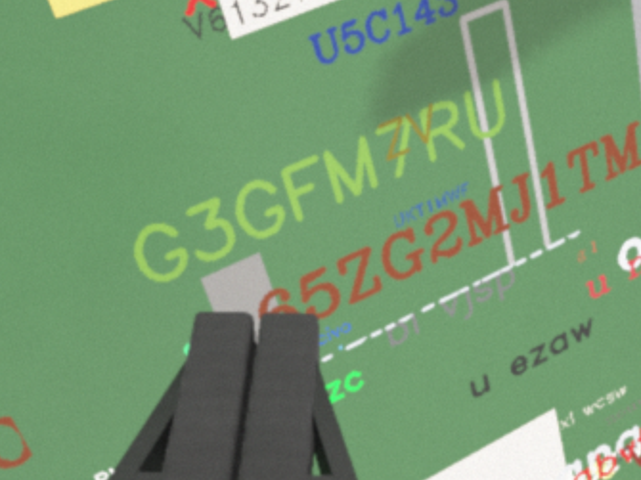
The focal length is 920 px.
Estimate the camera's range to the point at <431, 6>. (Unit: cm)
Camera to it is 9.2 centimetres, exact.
9.2
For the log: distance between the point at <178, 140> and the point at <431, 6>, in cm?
2.9
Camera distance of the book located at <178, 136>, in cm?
8.7
